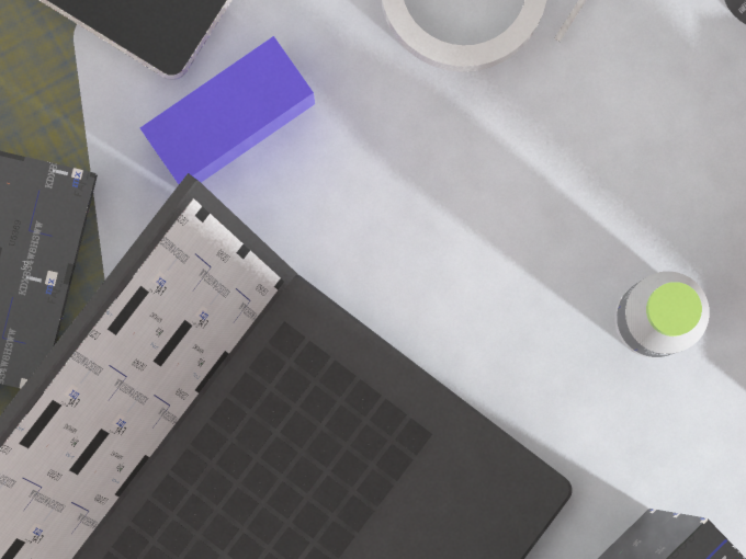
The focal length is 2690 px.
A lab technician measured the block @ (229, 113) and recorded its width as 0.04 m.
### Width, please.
0.04 m

